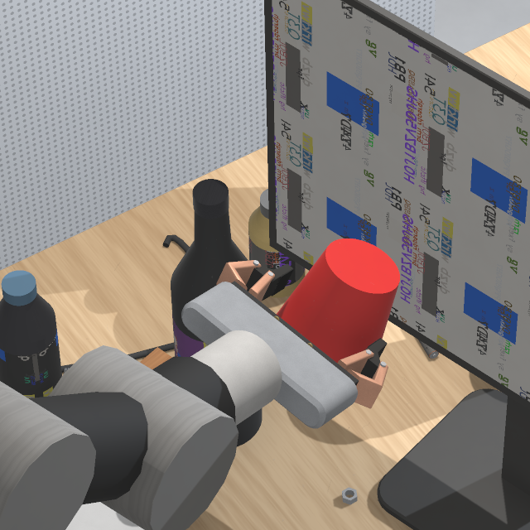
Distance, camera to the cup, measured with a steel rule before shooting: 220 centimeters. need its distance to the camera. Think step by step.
Distance = 220.0 cm (from the question)
So the depth is 220.0 cm.
